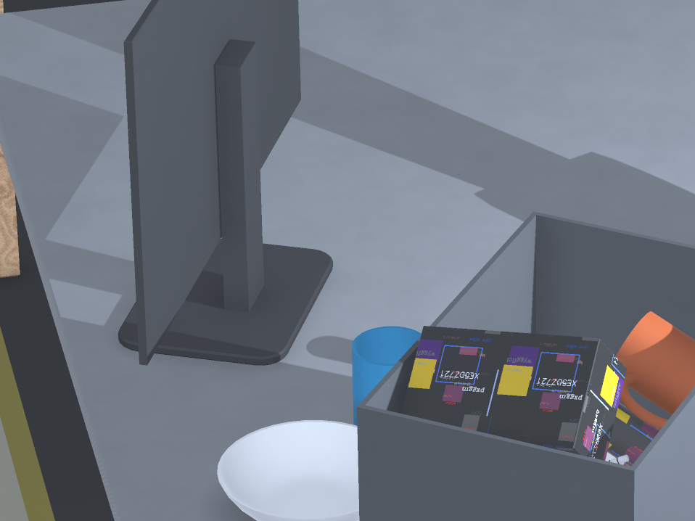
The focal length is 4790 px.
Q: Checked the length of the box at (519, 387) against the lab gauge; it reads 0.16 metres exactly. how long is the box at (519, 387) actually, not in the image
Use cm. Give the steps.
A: Real span = 16.0 cm (given)
There's nothing to calculate: the length is 16.0 cm.
